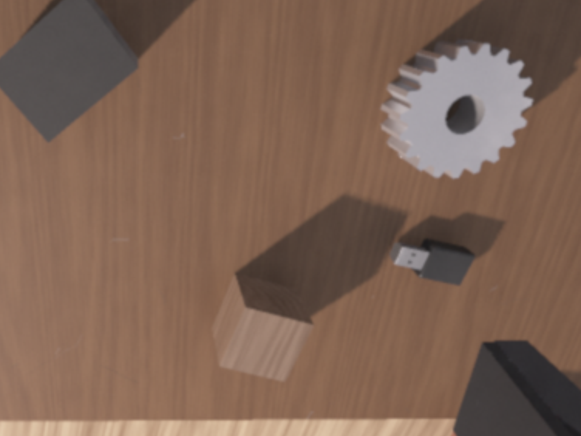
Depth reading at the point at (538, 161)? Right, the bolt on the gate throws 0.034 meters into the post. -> 0.253 meters
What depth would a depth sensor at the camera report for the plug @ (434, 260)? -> 0.248 meters
